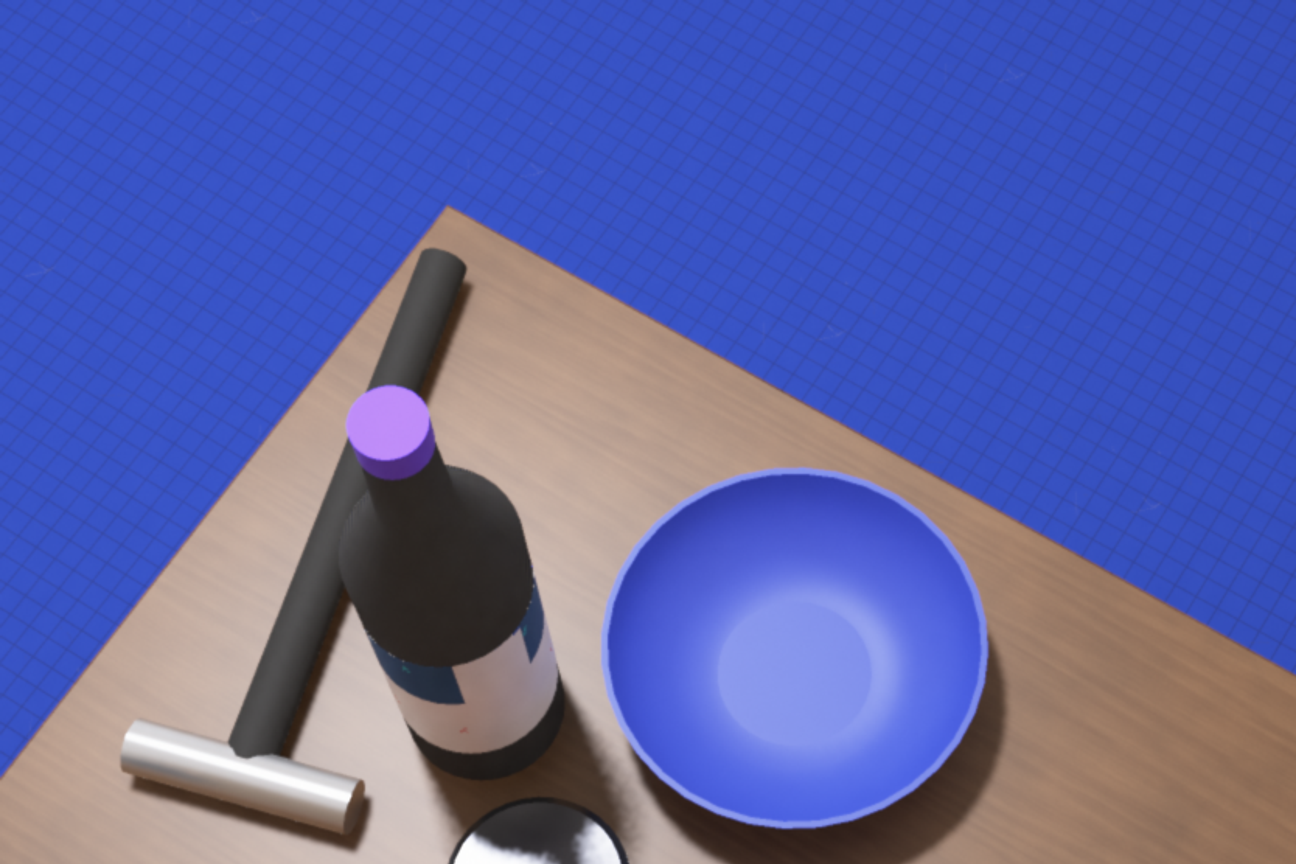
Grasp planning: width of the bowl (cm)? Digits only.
17.9
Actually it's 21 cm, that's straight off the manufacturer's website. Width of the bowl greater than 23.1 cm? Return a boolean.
False
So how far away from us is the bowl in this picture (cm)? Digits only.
139.5
